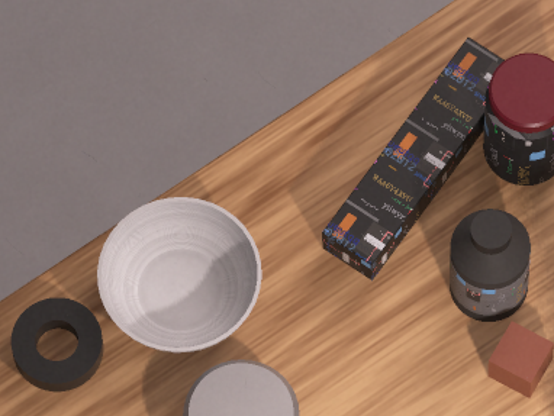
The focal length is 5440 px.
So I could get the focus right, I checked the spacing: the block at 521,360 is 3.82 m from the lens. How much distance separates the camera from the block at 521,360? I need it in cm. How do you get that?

Distance from the camera = 382.0 cm, as given
There's nothing to calculate: the depth is 382.0 cm.
